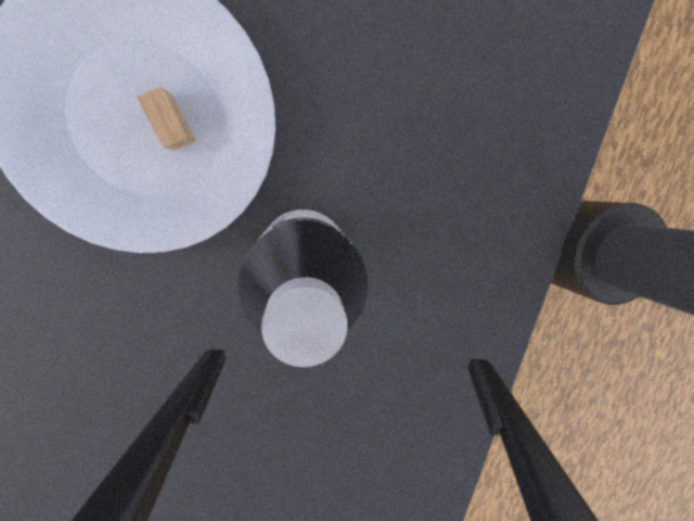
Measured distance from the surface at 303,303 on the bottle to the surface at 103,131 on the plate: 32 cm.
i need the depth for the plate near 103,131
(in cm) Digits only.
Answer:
35.4
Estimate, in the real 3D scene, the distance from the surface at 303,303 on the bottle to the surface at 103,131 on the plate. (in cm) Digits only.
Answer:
32
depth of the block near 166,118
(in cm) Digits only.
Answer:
33.2
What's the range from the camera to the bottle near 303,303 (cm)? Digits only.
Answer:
17.4
